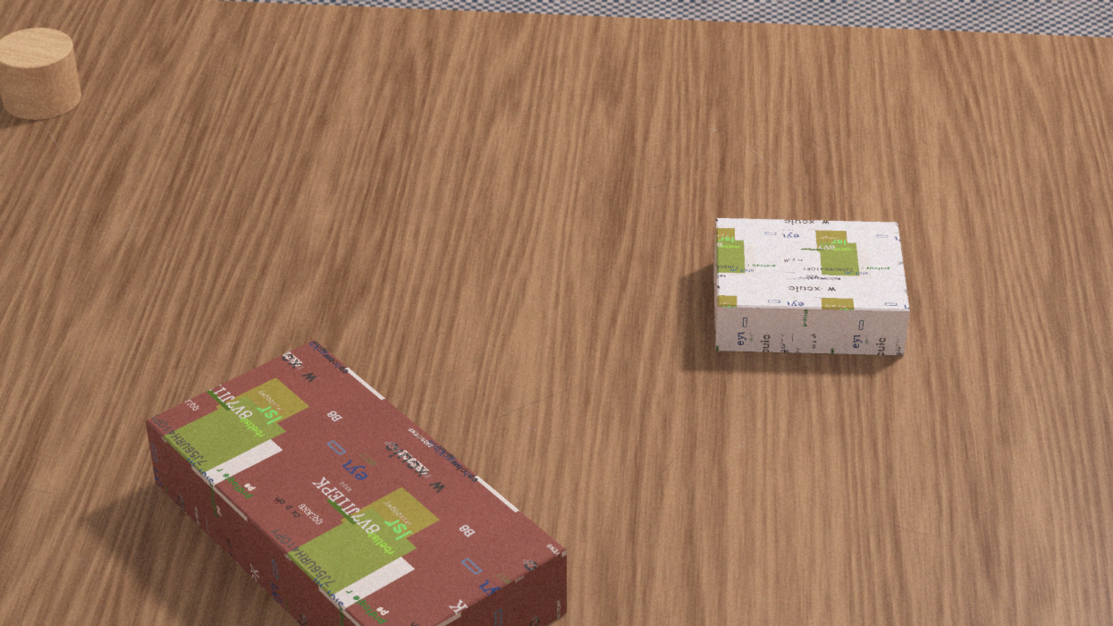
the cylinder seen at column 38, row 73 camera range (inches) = 45.4
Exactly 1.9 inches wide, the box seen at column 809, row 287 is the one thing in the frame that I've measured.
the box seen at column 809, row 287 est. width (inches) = 1.9
